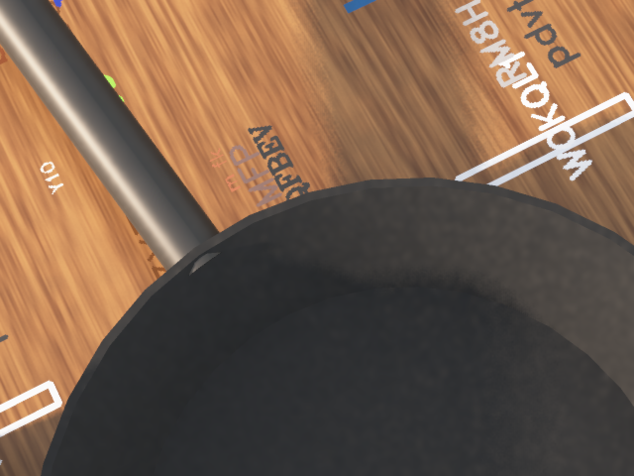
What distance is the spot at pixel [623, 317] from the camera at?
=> 0.386 m
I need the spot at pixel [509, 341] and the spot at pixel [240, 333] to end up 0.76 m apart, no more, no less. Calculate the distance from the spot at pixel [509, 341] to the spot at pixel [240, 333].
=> 0.095 m
